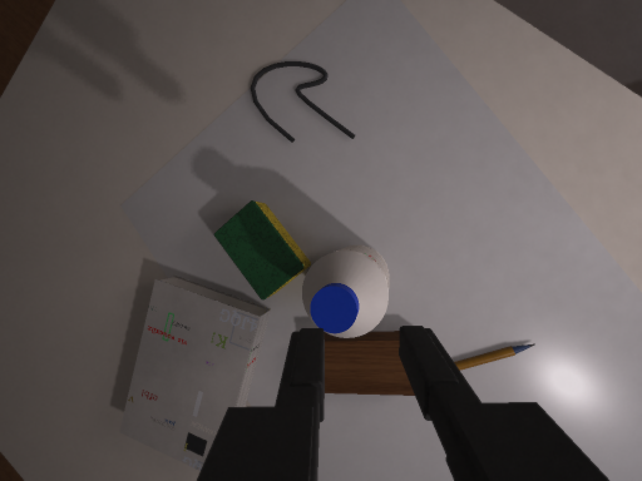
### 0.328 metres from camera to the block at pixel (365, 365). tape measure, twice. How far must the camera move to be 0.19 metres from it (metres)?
It works out to 0.138 metres.

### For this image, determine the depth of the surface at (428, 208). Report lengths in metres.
The surface at (428, 208) sits 0.341 metres from the camera.

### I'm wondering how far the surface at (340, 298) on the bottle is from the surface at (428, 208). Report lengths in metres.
In the real scene, the surface at (340, 298) on the bottle and the surface at (428, 208) are separated by 0.186 metres, point to point.

